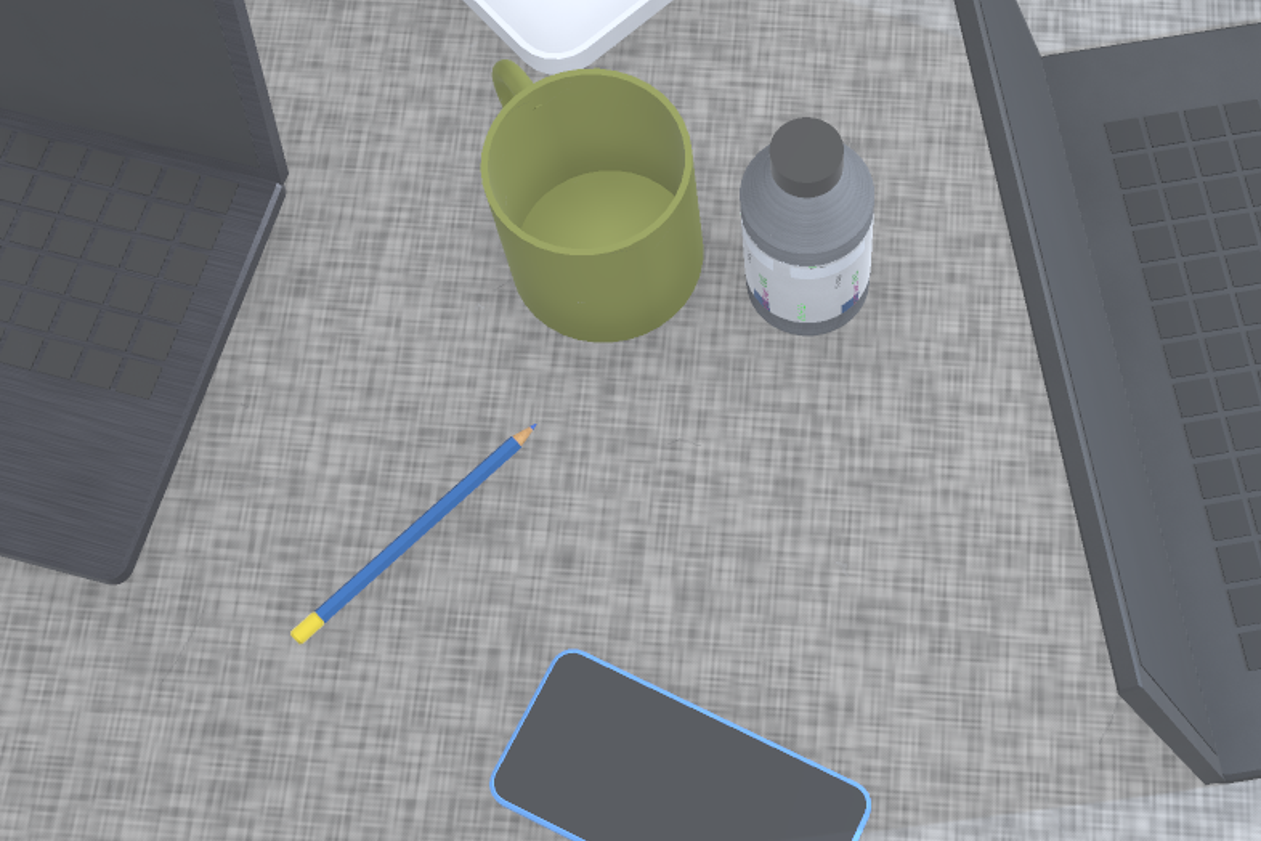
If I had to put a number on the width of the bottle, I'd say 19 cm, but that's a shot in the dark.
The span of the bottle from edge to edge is 5.4 cm.
